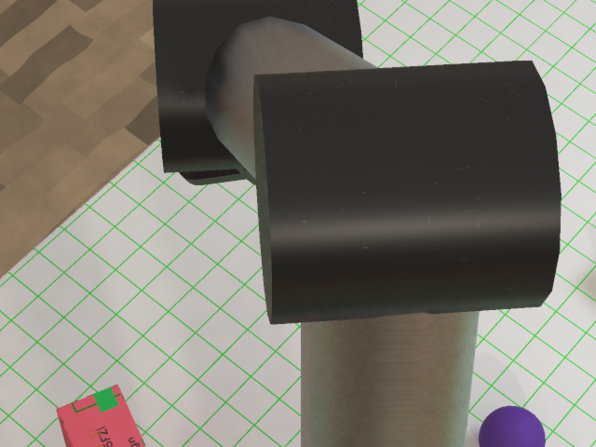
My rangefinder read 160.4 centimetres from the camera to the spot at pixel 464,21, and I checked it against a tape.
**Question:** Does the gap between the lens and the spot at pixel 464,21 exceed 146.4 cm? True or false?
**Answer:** true

